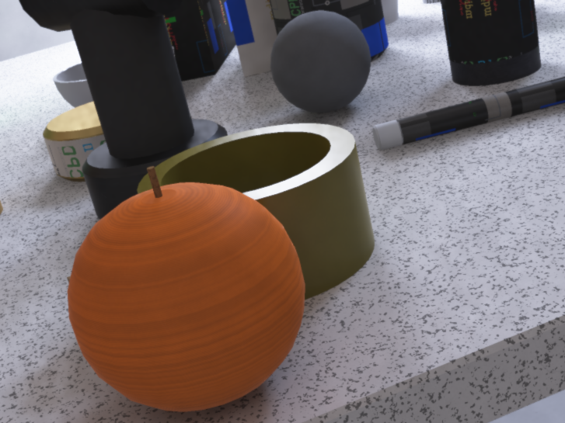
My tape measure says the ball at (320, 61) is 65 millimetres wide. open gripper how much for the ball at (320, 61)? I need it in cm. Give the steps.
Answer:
Physical size ≈ 6.5 cm (given)
There's nothing to calculate: the width is 6.5 cm.
